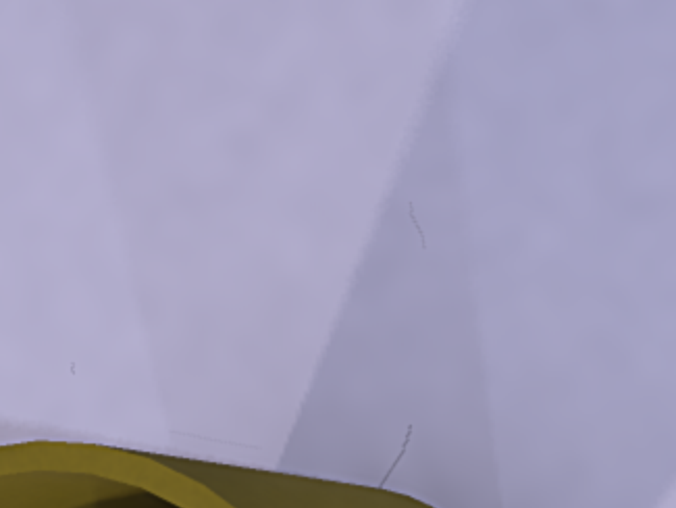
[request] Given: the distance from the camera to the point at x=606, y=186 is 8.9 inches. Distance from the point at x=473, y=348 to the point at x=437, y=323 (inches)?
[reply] 0.3 inches.
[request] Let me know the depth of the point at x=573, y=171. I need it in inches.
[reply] 9 inches.
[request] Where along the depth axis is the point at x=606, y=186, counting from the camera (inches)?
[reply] 8.9 inches.
